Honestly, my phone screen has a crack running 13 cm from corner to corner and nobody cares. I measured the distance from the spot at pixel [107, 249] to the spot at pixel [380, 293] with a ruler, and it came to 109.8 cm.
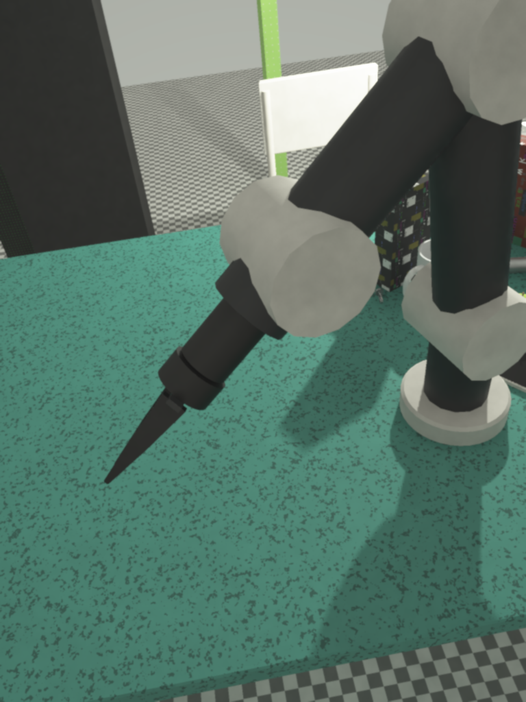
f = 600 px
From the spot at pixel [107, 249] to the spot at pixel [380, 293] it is 109.8 cm.
